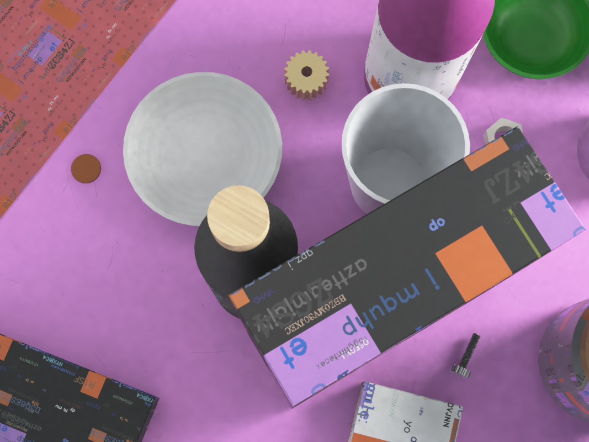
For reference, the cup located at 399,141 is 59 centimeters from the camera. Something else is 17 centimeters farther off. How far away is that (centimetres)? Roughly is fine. 76
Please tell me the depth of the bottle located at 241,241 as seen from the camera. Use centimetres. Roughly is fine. 40
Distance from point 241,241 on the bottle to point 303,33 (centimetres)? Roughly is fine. 26
